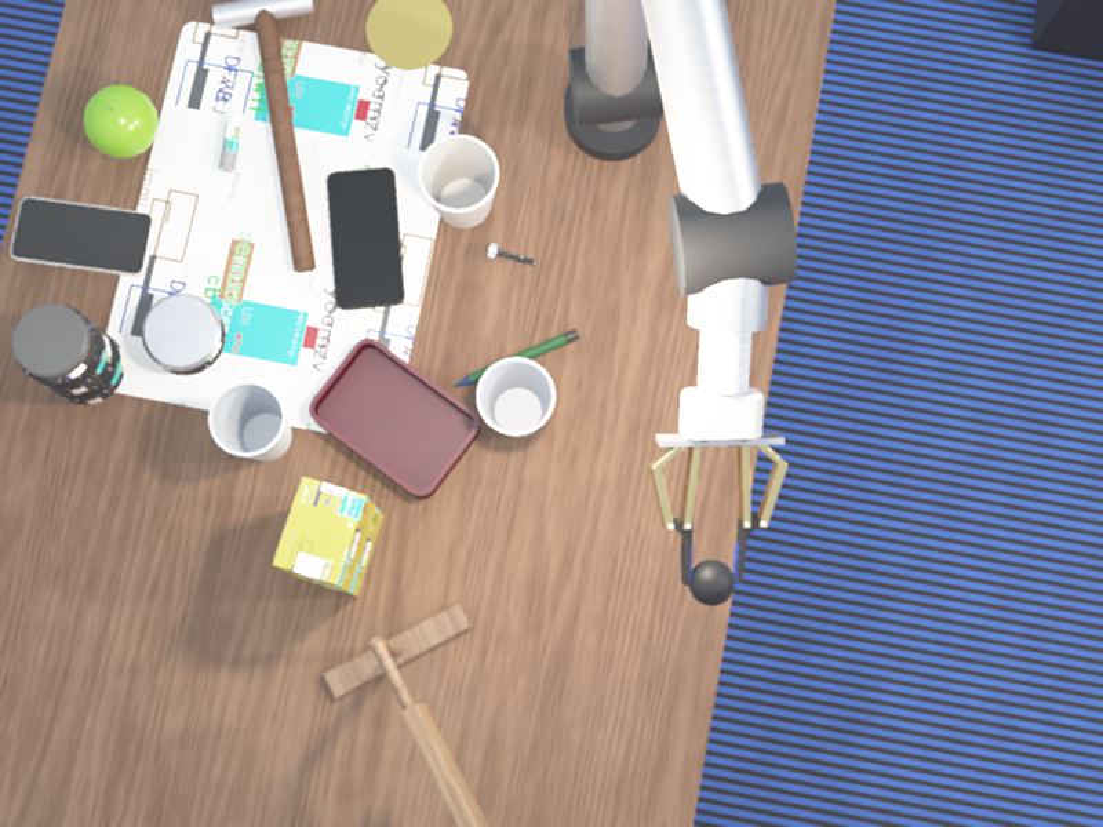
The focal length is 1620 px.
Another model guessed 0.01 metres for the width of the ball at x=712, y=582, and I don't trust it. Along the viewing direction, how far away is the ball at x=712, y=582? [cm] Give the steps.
Actual span ~ 3.6 cm
Edges: (691, 583), (734, 583)
Apparent span = 734 - 691 = 43 px
Distance from the camera = focal length * actual span / apparent span = 1620 * 3.6 / 43 = 135.6 cm
